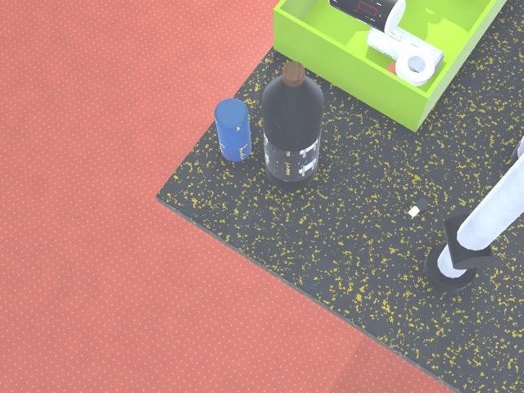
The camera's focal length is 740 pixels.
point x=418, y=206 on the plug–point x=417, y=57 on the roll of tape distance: 10.2 inches
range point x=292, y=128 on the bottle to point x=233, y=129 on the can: 5.9 inches
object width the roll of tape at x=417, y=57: 2.5 inches
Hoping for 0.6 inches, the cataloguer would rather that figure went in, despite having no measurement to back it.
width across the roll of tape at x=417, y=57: 2.5 inches
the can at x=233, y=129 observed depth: 45.3 inches
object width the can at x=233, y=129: 2 inches
